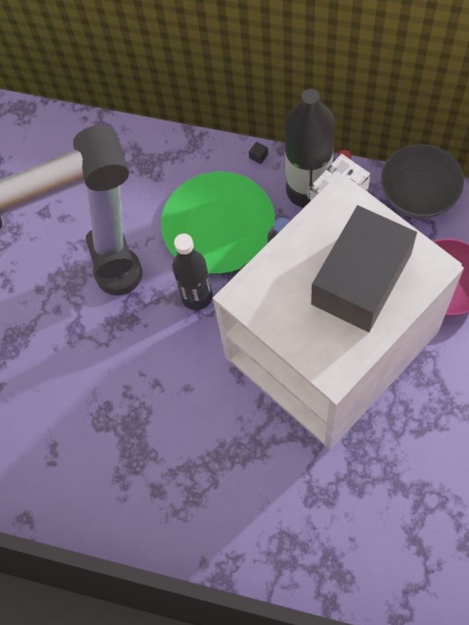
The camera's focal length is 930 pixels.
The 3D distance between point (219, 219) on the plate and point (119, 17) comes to 0.61m.
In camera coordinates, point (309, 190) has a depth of 1.76m.
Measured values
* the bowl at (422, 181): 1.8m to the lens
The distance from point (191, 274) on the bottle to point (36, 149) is 0.51m.
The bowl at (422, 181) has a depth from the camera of 1.8m.
